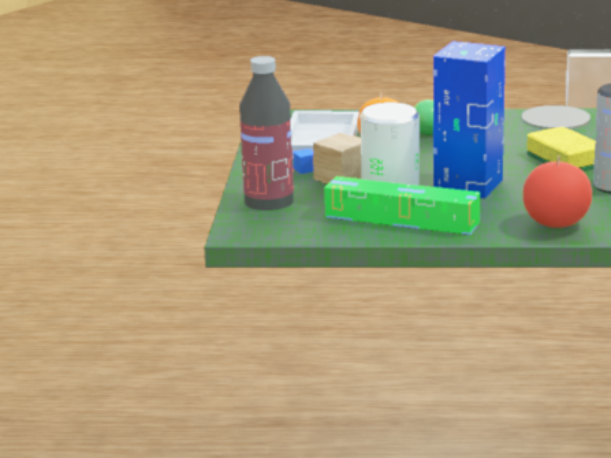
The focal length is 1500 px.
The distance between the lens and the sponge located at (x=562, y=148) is 1.98m.
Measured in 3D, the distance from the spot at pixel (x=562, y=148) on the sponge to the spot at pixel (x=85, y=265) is 1.63m.
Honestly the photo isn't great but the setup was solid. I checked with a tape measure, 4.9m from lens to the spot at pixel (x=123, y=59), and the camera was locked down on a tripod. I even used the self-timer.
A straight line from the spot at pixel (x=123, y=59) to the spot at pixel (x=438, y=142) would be 3.12m long.
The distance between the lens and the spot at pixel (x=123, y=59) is 4.9m.
